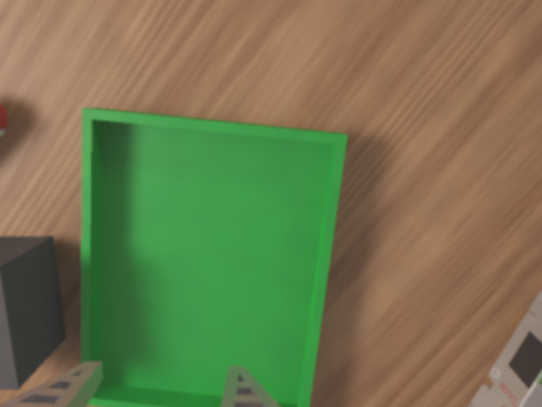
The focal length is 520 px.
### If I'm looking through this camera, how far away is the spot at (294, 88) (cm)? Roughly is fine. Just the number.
22

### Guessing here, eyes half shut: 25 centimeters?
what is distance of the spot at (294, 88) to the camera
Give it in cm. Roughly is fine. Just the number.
22

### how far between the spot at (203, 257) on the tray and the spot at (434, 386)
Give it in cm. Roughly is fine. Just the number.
12

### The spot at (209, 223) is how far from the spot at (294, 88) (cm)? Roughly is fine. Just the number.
7

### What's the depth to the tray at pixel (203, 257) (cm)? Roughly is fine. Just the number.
23

